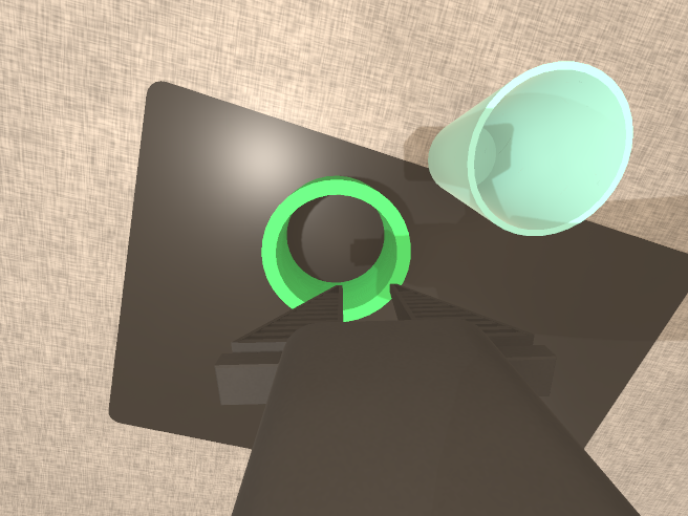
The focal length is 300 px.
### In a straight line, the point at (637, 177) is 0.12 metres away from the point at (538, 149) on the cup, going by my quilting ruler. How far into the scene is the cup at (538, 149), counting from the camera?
0.18 metres.

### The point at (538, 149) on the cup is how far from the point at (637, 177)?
0.12 metres.

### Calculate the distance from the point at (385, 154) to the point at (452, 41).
0.08 metres.

